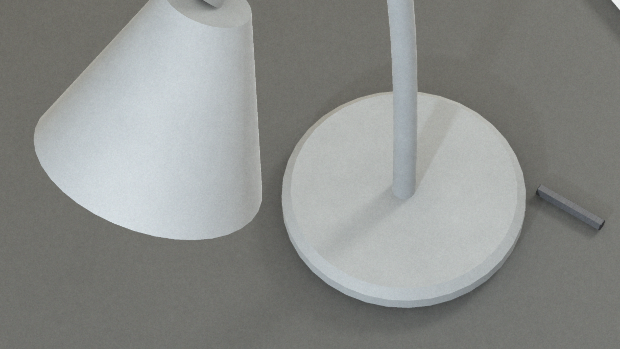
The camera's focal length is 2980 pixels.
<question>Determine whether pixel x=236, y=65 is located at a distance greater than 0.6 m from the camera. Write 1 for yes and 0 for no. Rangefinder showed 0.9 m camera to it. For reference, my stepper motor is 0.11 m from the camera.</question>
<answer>1</answer>
